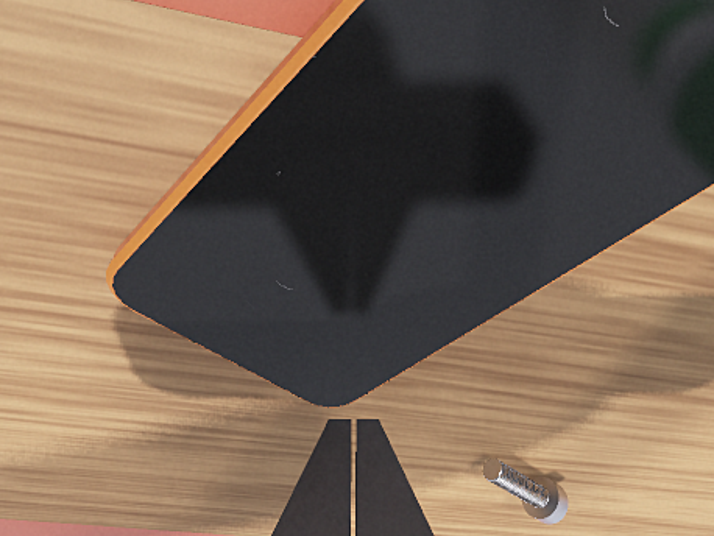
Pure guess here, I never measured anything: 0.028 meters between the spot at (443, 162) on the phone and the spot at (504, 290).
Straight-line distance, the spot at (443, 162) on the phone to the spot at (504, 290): 0.039 meters.
